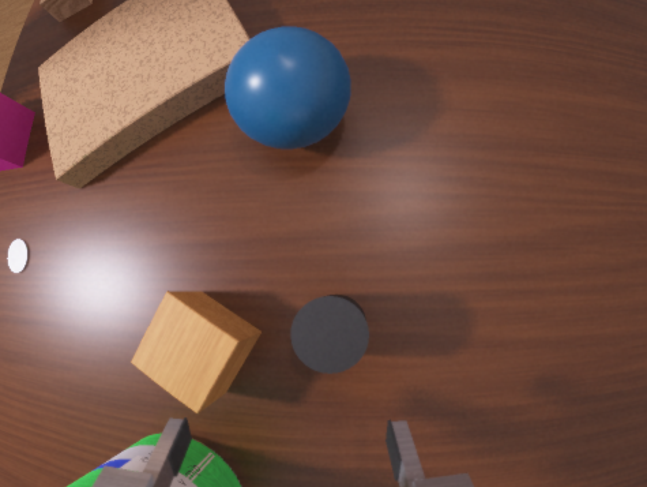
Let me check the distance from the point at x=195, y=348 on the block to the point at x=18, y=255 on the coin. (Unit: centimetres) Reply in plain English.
They're about 16.3 centimeters apart.
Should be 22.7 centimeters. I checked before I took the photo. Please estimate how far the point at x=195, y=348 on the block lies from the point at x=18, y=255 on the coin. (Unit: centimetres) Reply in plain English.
It's 22.7 centimeters, as stated.
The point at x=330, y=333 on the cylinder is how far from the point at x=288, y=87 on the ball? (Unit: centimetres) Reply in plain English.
I get 12.8 centimeters.
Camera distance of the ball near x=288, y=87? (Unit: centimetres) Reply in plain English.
It's 19.1 centimeters away.
